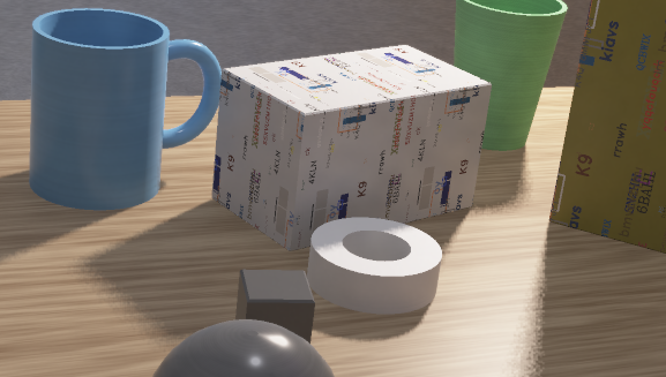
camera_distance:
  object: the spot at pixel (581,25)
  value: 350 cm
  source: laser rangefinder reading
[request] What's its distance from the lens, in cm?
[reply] 350 cm
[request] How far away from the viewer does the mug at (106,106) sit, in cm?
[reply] about 61.9 cm
